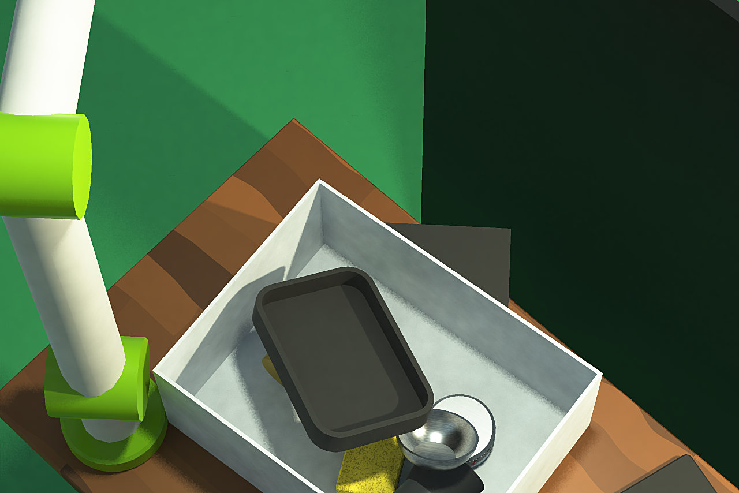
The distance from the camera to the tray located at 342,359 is 7.3 feet.
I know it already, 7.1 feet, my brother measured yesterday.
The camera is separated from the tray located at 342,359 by 7.1 feet.
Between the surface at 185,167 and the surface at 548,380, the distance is 4.3 feet.
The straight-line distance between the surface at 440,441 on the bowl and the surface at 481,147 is 2.3 feet.
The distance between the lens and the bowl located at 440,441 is 7.1 feet.
